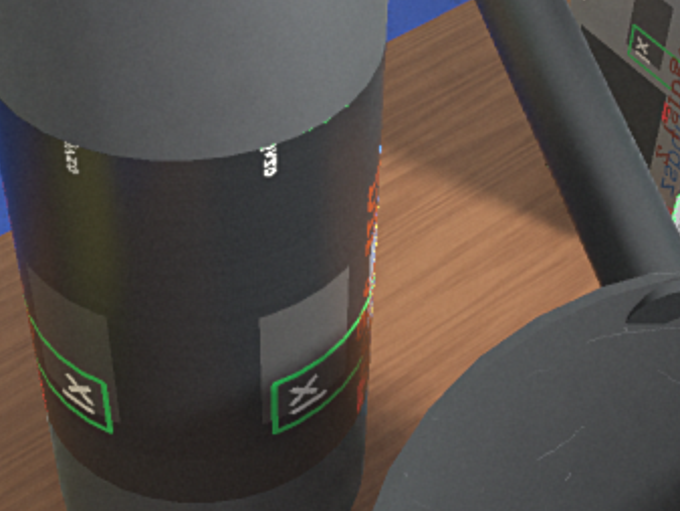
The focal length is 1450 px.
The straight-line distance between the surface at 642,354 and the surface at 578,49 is 7.9 cm.
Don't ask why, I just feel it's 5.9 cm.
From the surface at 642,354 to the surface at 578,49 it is 7.9 cm.
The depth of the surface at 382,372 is 44.9 cm.
